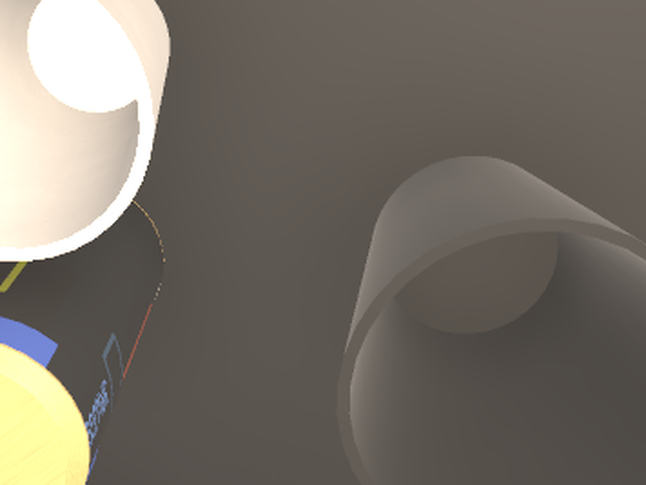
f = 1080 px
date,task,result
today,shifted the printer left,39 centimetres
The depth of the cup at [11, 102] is 30.7 centimetres.
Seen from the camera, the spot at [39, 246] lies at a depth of 24 centimetres.
